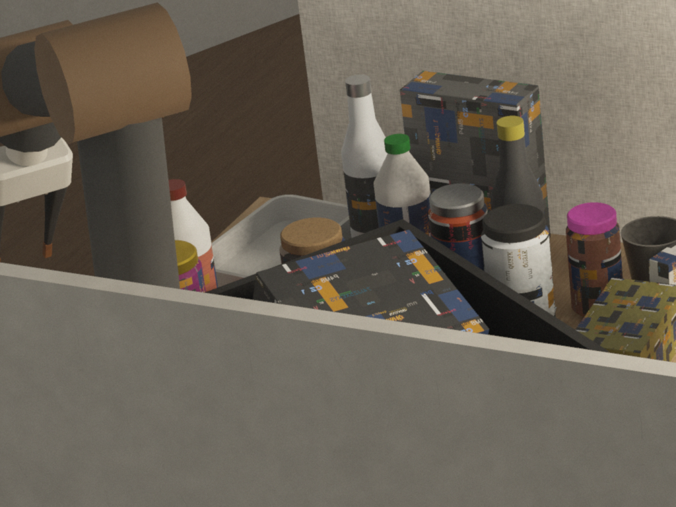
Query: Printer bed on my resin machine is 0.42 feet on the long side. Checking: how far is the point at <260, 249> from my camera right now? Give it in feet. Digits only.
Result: 9.8
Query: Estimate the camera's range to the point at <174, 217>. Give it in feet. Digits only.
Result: 9
